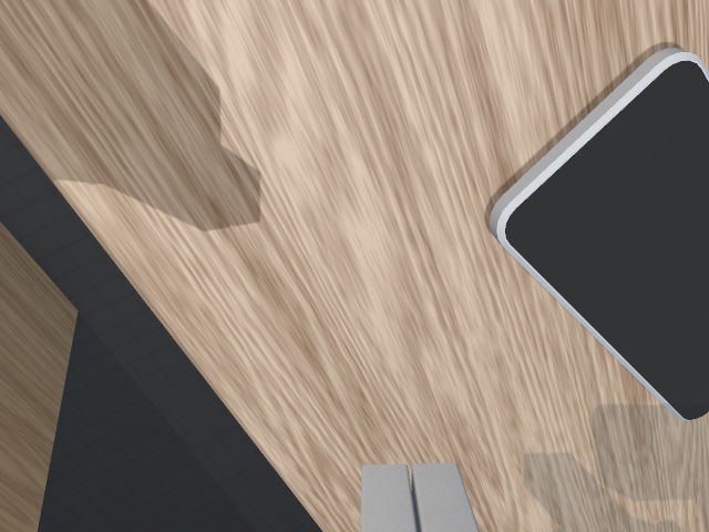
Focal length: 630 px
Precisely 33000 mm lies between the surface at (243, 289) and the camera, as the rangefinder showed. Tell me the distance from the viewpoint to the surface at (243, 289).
I think there's been a mix-up: it looks like 186 mm, not 33000 mm.
